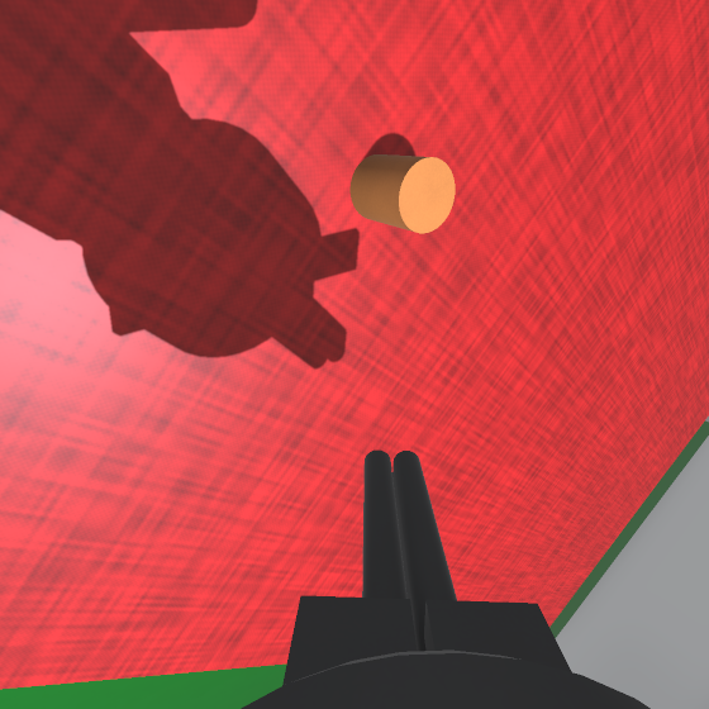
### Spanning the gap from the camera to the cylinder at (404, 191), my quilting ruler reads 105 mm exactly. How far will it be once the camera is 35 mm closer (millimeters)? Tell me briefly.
That would be 70 mm.

